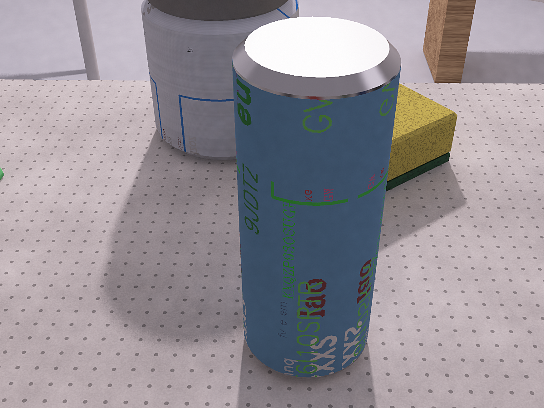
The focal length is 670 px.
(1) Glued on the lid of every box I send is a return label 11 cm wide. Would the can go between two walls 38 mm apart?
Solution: nope
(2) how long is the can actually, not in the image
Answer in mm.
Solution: 138 mm
